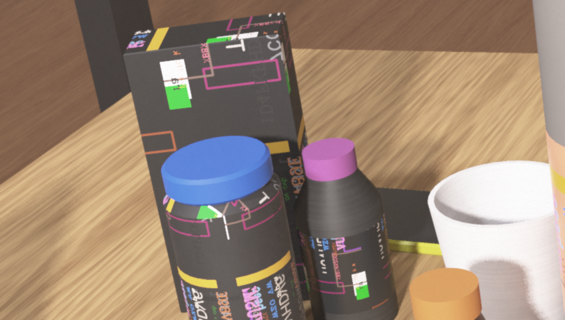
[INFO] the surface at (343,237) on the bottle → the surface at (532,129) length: 30 cm
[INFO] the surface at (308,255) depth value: 82.6 cm
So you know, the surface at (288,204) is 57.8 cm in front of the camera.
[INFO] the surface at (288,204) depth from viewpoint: 57.8 cm
